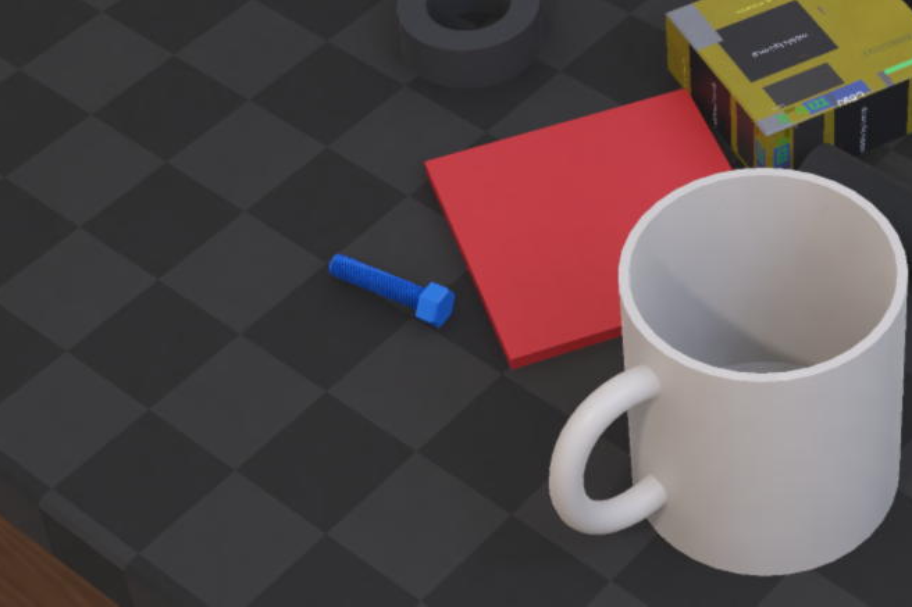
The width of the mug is 88 millimetres.
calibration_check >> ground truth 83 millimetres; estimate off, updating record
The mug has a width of 83 millimetres.
